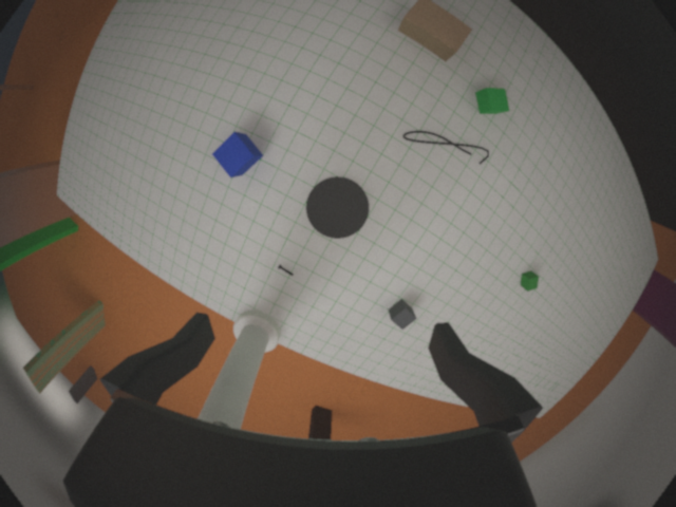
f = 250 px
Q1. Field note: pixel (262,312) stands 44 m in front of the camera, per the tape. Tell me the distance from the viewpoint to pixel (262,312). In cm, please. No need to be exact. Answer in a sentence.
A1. It looks closer to 44 cm, so I'd double-check that 44 m.

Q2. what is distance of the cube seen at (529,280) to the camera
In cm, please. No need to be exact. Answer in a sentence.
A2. It's roughly 37 cm from the lens.

